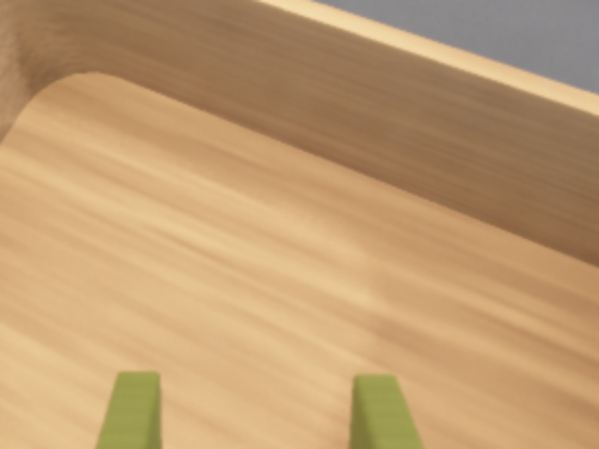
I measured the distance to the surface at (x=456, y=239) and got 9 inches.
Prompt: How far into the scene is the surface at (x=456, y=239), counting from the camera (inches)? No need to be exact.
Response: 9 inches

